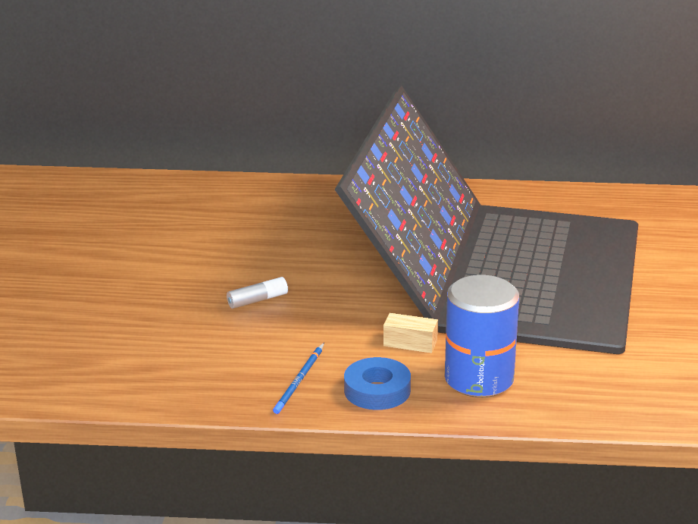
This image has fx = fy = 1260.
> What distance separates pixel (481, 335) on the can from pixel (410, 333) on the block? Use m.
around 0.13 metres
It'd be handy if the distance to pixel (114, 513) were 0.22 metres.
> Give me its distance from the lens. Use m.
around 2.25 metres
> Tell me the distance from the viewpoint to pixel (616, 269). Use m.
around 1.53 metres
